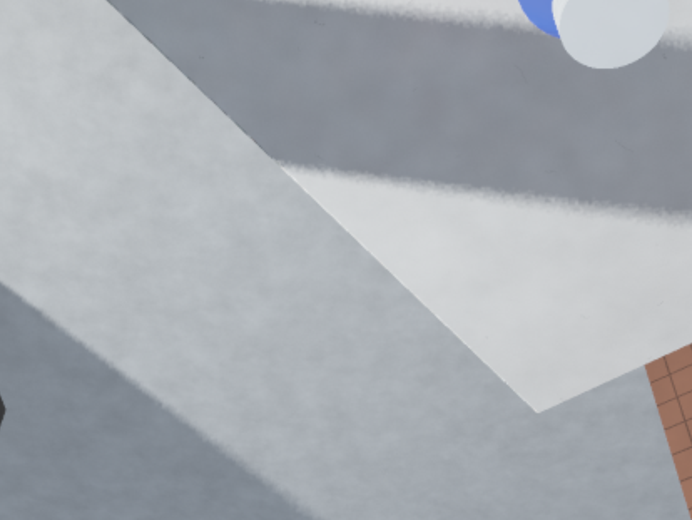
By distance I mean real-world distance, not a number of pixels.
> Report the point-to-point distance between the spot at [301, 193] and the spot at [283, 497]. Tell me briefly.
864 mm
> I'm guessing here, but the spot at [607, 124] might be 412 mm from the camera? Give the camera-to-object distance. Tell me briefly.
Maybe 402 mm.
